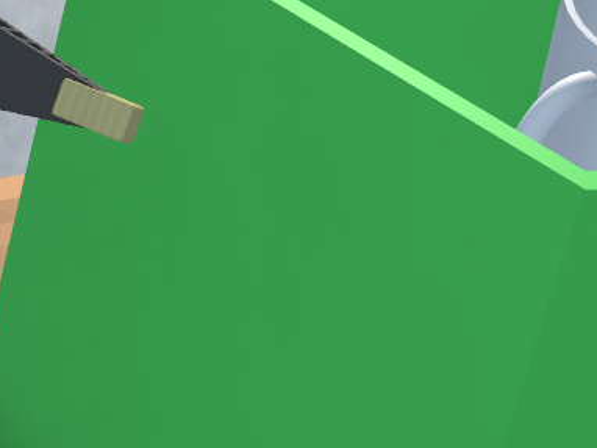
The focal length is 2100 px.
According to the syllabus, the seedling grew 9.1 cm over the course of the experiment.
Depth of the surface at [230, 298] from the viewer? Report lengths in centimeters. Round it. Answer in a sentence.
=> The depth is 68 cm.
